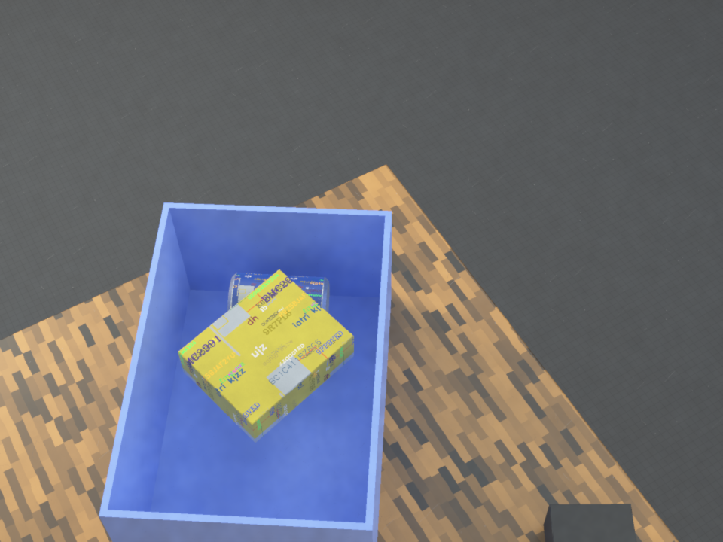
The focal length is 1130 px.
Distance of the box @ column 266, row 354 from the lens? 116.8 centimeters
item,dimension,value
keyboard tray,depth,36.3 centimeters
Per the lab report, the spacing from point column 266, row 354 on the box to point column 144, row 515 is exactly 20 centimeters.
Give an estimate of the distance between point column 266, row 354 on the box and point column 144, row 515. 20 centimeters
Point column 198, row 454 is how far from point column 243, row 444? 5.1 centimeters
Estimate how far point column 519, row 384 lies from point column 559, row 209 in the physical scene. 119.1 centimeters
